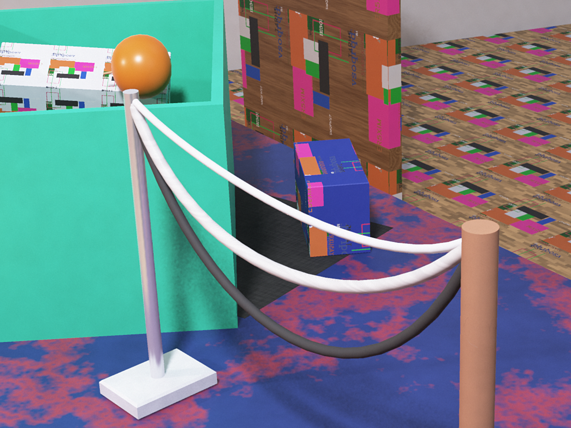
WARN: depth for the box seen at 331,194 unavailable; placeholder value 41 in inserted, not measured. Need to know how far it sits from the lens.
50.6 in

